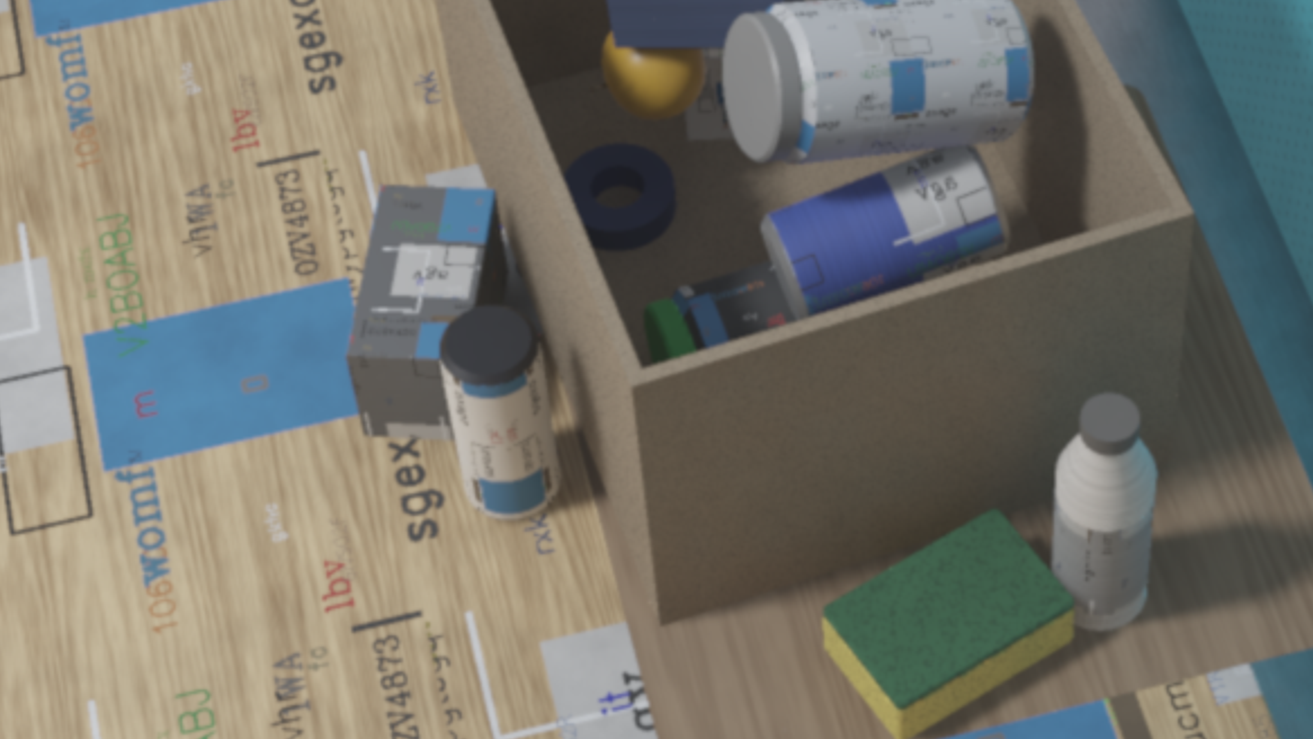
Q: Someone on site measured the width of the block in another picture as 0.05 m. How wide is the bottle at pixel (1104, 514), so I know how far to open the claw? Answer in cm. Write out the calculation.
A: Depth ≈ 176.3 cm
Edge pixels: (1054, 509), (1151, 515)
Size in the image = √((1151 - 1054)² + (515 - 509)²) = 97 px
Focal length ≈ 3420 px
True size = depth · size in the image / focal length = 176.3 · 97 / 3420 = 5.0 cm
